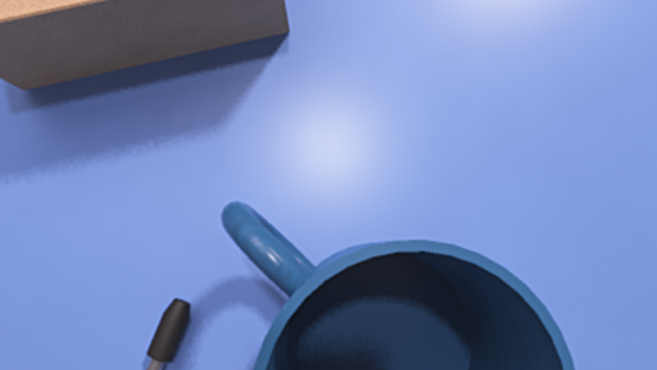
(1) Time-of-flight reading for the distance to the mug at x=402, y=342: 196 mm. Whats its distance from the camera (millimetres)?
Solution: 196 mm
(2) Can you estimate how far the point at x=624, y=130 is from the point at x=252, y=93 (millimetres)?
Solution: 140 mm
